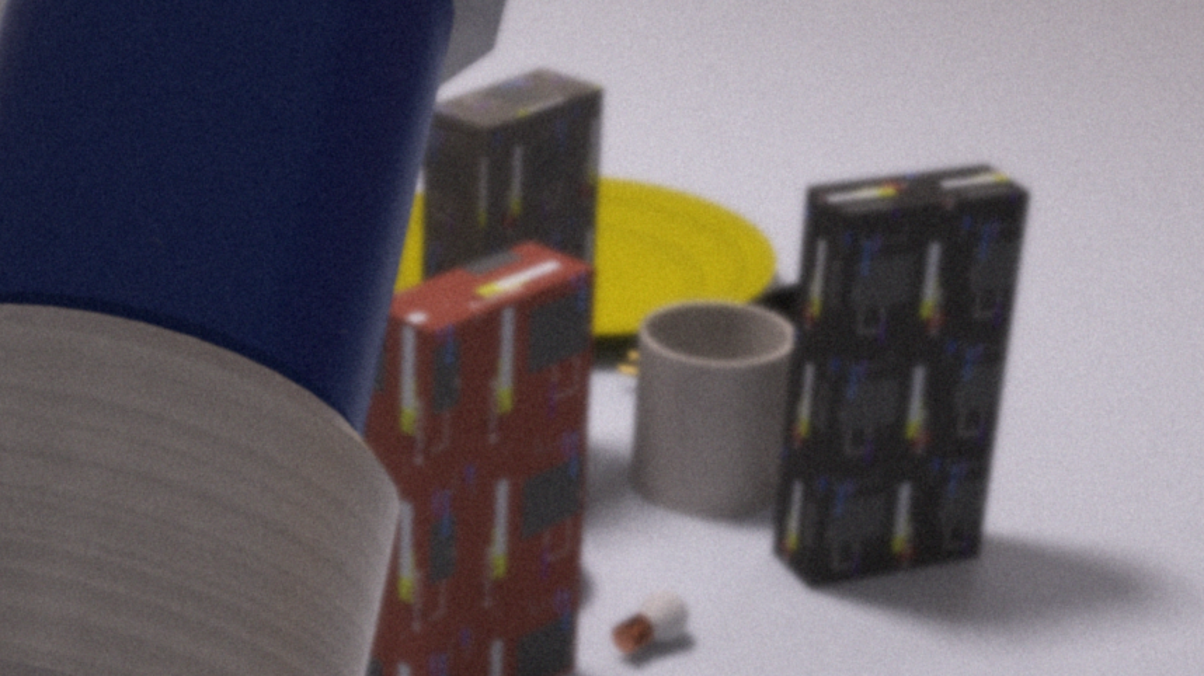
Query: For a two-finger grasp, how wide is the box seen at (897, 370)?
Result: 3.9 in
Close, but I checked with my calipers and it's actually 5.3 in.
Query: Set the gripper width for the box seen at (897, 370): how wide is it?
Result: 5.3 in
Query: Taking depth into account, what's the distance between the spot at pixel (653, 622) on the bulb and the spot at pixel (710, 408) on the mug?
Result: 7.3 in
